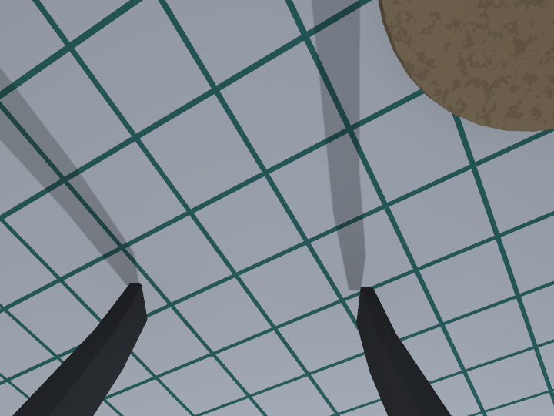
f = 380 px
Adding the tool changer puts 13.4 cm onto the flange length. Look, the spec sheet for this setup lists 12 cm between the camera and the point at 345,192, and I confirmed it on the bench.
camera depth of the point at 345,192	12 cm
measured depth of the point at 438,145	11.3 cm
